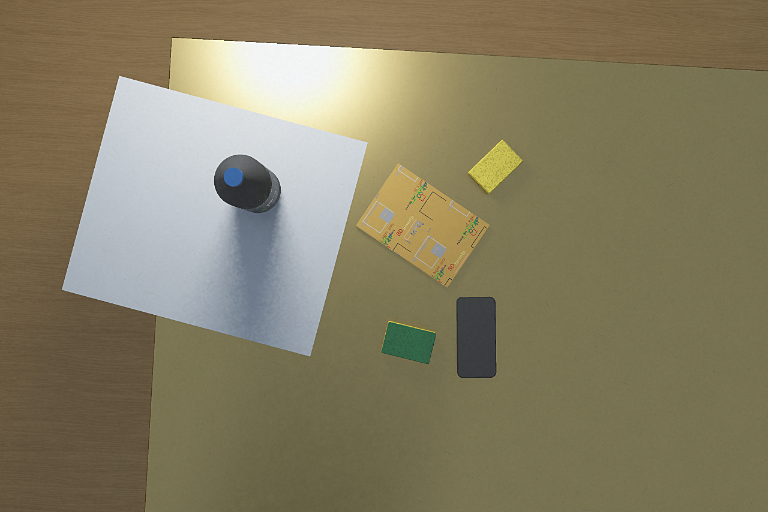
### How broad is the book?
approx. 0.14m

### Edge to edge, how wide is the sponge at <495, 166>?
approx. 0.06m

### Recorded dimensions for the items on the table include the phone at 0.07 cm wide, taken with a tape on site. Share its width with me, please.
It looks closer to 0.07m, so I'd double-check that 0.07 cm.

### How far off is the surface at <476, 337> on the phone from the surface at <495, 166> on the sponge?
approx. 0.32m

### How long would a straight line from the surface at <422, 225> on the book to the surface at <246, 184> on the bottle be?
approx. 0.4m

